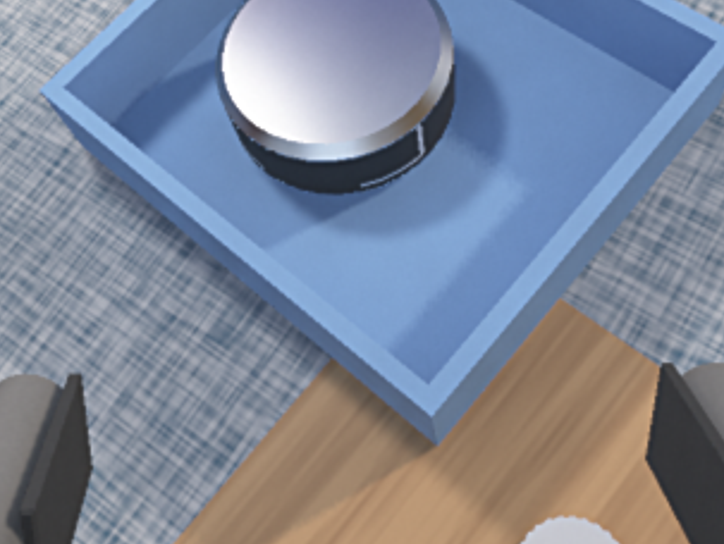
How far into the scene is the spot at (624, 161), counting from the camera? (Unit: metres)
around 0.295 m
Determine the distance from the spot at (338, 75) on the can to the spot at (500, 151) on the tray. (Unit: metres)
around 0.066 m
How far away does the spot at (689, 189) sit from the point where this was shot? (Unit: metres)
around 0.334 m
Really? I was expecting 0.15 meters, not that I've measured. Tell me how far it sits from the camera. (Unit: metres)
around 0.334 m
